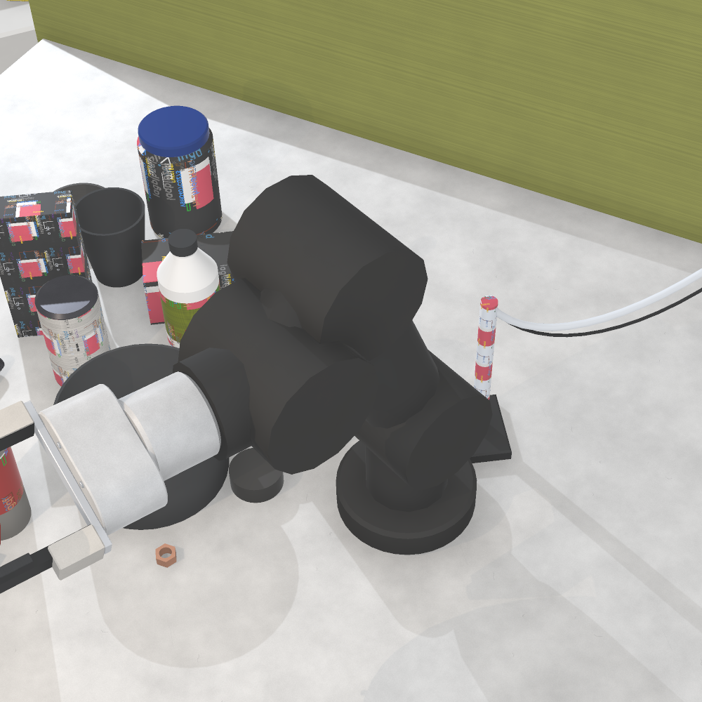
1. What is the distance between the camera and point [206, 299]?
Around 55.7 in
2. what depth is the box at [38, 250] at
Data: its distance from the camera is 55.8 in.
55.8 in
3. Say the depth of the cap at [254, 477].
Around 52.7 in
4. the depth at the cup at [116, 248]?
Around 59.3 in
